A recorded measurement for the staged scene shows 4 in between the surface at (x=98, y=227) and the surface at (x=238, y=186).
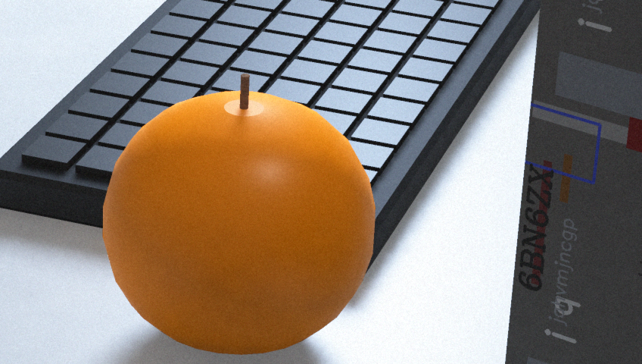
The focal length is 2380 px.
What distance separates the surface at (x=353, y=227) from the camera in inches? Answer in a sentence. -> The surface at (x=353, y=227) is at a depth of 22 in.
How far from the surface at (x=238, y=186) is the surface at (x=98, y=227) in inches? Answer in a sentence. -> Measured in 3D, the distance from the surface at (x=98, y=227) to the surface at (x=238, y=186) is 4 in.
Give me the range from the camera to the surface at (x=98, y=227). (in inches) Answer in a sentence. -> The distance from the camera to the surface at (x=98, y=227) is 26 in.
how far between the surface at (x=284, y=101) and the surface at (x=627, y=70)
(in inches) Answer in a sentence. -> From the surface at (x=284, y=101) to the surface at (x=627, y=70) it is 4 in.
